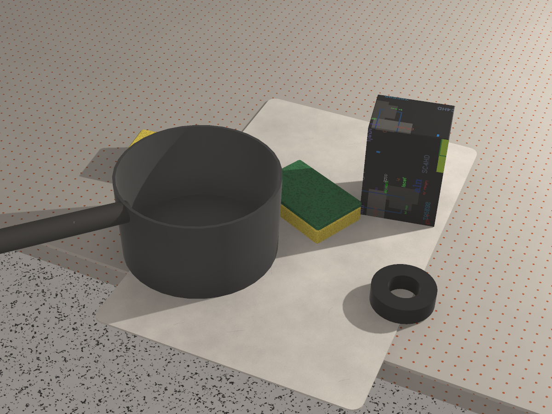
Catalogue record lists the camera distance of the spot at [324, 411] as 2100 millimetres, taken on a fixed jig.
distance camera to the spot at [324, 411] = 2100 millimetres
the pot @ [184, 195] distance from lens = 1213 millimetres
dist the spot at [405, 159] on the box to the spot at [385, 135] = 42 millimetres
